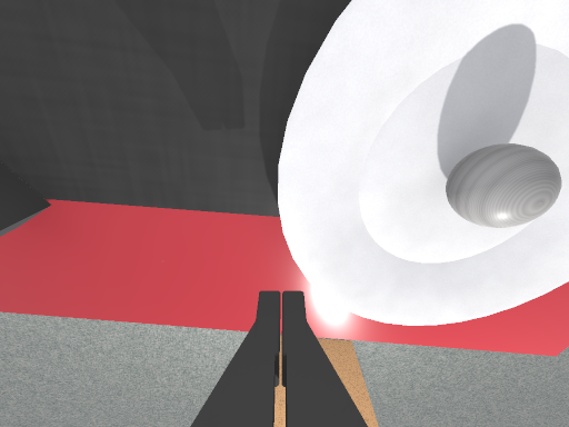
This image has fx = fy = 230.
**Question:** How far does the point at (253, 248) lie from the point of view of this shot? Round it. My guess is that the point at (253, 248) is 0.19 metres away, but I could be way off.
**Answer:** approximately 0.15 metres

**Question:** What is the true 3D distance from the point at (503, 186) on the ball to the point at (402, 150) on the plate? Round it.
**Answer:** approximately 0.04 metres

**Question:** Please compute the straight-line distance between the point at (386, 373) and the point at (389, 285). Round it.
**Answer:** approximately 1.65 metres

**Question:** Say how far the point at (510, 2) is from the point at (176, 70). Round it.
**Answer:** approximately 0.14 metres

